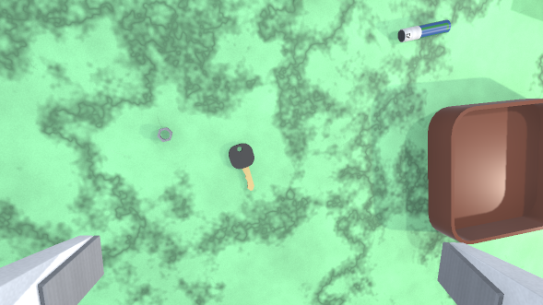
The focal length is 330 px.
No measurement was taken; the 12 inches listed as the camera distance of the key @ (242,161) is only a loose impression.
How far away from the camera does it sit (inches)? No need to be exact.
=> Around 10 inches.
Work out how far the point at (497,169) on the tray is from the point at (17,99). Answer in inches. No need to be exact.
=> Around 16 inches.
